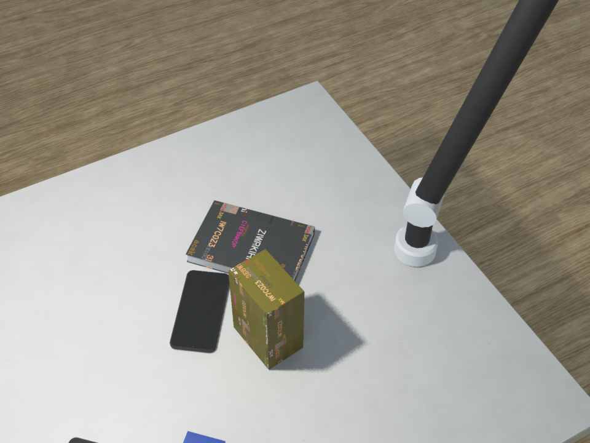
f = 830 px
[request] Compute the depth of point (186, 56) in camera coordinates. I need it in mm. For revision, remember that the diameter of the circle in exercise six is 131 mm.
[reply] 2803 mm
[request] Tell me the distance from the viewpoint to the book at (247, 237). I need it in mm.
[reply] 1407 mm
